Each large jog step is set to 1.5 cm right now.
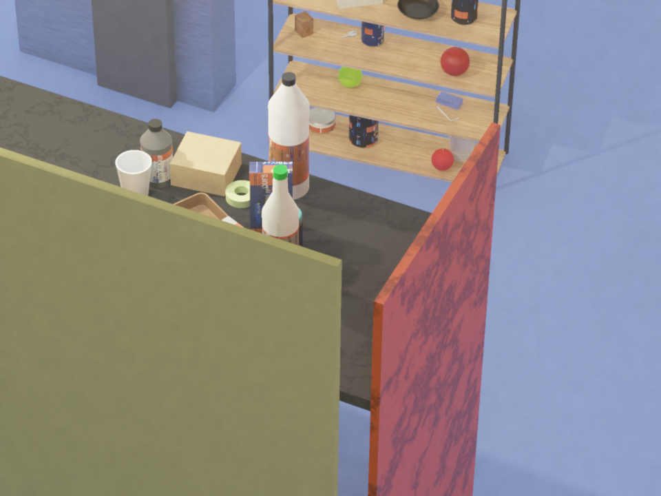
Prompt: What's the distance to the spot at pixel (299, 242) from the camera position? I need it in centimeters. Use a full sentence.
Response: The spot at pixel (299, 242) sits 508 cm from the camera.

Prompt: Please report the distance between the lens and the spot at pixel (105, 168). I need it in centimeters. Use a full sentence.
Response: The spot at pixel (105, 168) is at a depth of 532 cm.

